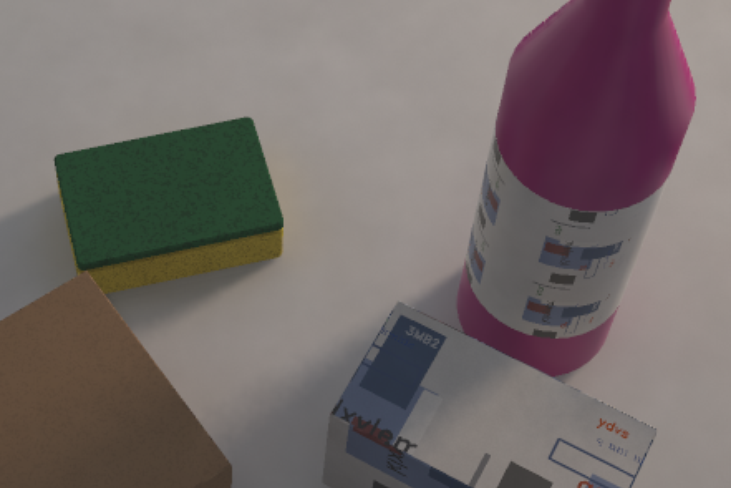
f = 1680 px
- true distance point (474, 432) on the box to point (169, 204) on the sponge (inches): 7.8
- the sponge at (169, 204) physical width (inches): 2.9
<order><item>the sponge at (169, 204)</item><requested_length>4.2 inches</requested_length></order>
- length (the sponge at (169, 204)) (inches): 4.1
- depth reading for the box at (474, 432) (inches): 28.3
